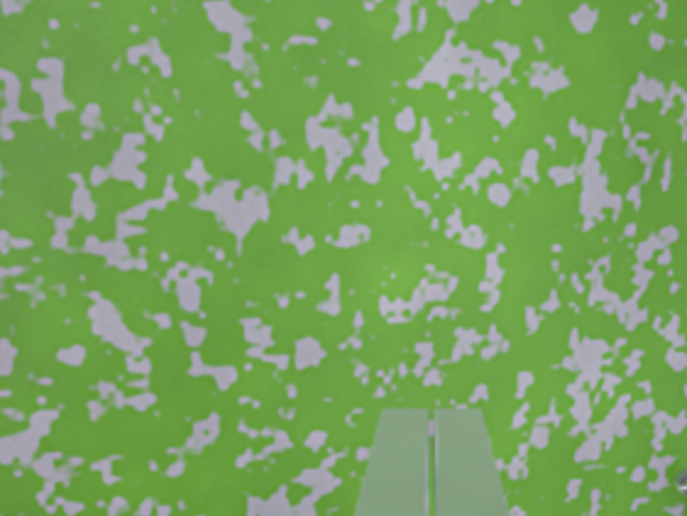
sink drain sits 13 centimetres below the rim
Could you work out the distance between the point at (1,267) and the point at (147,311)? 3 centimetres
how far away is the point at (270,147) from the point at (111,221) 3 centimetres
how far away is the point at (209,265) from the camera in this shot 19 centimetres
